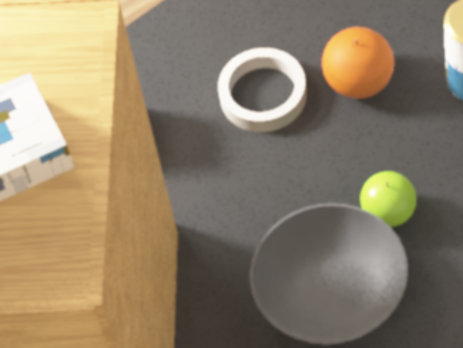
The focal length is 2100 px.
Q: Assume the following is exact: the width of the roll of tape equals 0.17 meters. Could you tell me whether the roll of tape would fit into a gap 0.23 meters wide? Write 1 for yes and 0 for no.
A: 1
